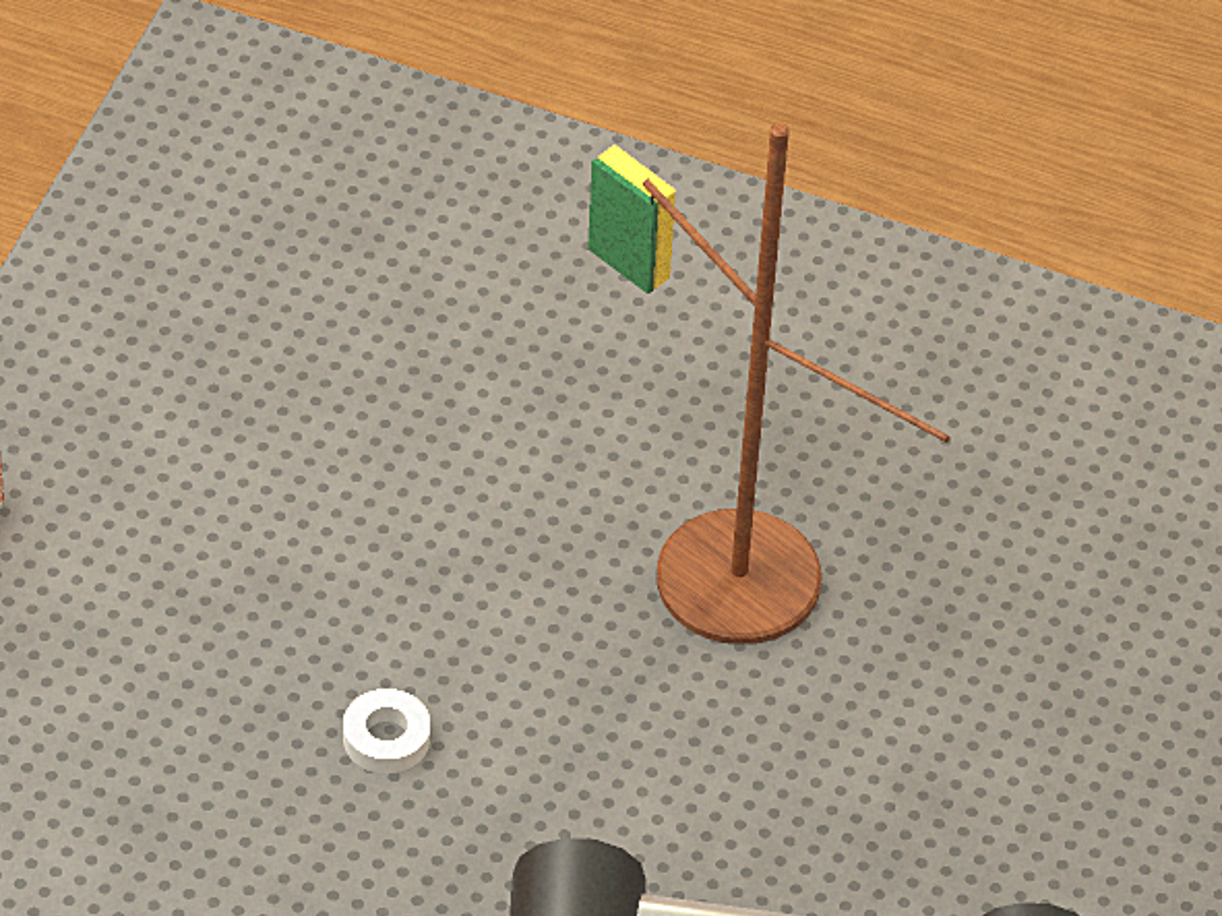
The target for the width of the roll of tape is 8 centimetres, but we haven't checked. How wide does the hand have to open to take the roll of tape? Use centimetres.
6
